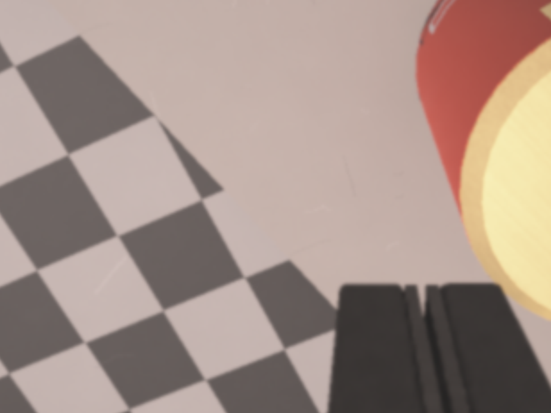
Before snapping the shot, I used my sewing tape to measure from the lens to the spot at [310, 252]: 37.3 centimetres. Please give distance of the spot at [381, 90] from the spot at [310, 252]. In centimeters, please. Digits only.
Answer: 7.7
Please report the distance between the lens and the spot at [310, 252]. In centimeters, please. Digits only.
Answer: 37.3
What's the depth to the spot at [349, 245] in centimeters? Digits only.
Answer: 37.1
